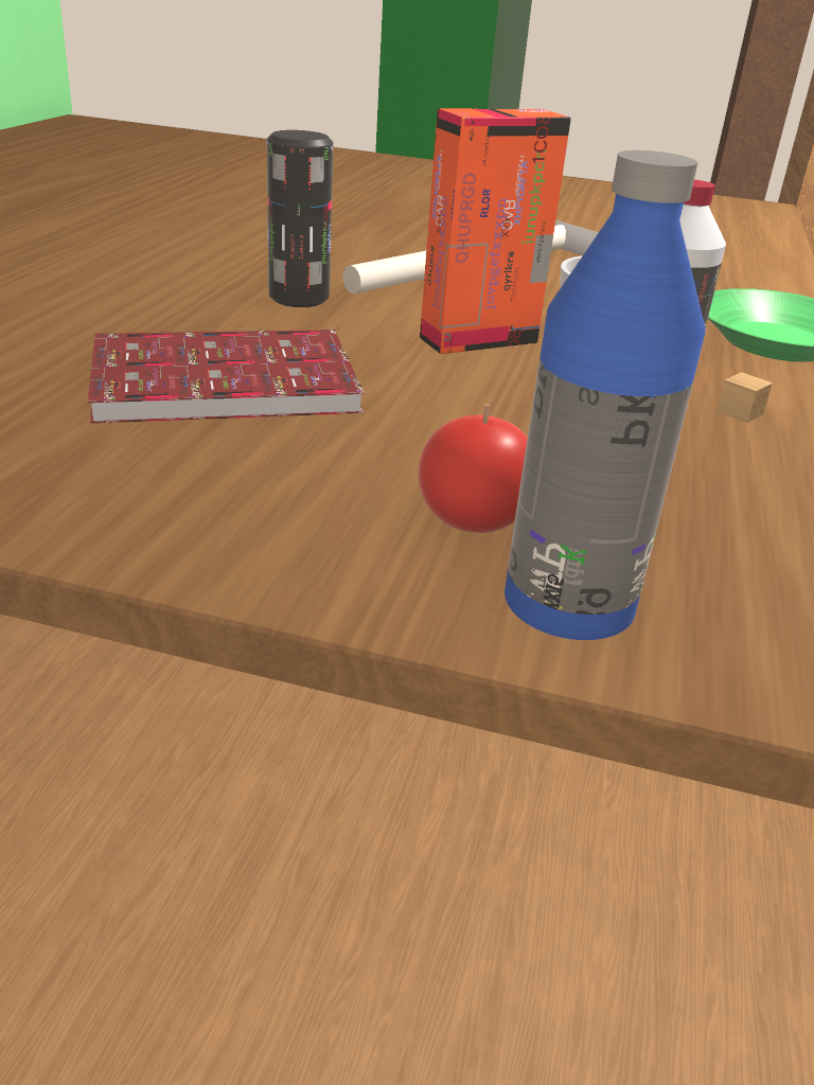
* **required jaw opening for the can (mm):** 51
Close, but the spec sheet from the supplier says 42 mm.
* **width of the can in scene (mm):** 42
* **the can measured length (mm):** 113
